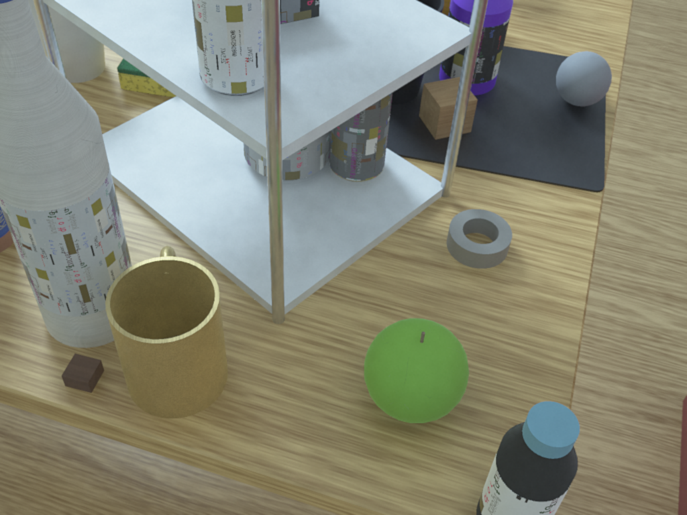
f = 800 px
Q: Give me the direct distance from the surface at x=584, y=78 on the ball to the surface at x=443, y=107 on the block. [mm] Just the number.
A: 157
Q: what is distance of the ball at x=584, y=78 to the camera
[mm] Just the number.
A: 825
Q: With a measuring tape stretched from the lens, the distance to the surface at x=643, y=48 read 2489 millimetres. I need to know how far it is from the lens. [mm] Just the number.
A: 2489
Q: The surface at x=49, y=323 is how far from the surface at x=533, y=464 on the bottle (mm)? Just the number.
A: 375
